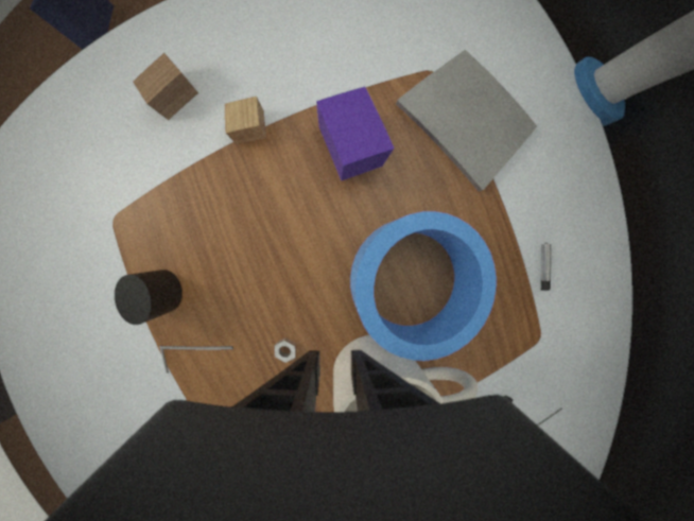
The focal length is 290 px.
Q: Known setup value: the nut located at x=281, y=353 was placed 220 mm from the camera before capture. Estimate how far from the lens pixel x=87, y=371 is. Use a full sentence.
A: Relative to the camera, pixel x=87, y=371 sits at a depth of 215 mm.
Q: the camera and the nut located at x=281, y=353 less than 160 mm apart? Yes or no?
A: No
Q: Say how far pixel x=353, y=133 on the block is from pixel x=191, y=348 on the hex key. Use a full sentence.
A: The Euclidean distance from pixel x=353, y=133 on the block to pixel x=191, y=348 on the hex key measures 217 mm.
